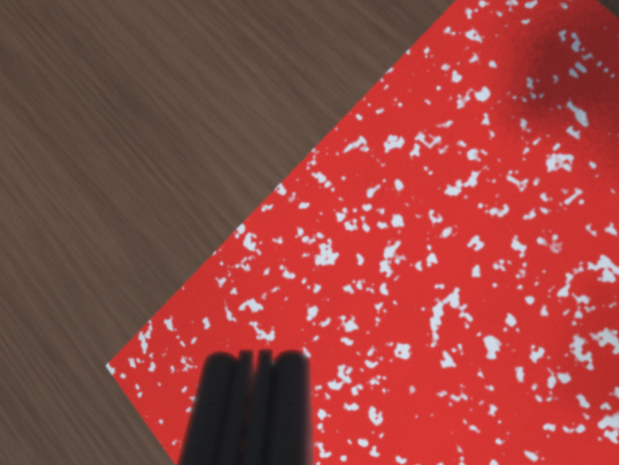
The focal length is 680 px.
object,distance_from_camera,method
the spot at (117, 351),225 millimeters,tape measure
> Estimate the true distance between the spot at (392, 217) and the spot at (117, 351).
~103 millimeters
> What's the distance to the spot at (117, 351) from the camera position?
225 millimeters
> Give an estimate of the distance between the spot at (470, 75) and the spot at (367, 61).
~30 millimeters
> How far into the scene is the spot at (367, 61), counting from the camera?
~197 millimeters
